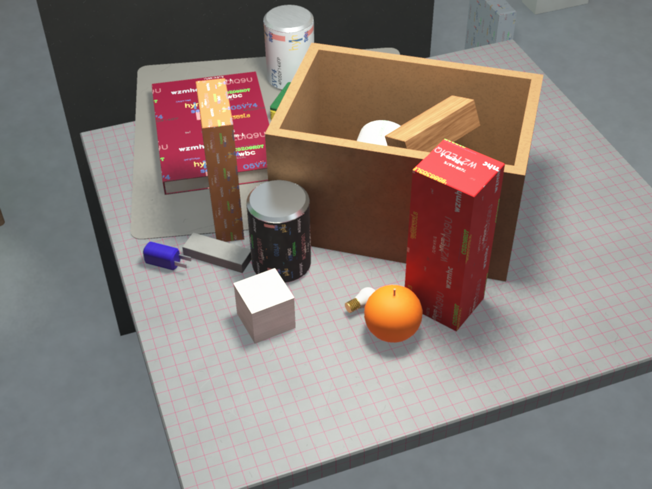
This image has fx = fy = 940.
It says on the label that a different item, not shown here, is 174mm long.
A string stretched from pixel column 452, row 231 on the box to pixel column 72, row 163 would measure 1811mm.
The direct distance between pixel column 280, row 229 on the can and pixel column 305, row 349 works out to 141mm.
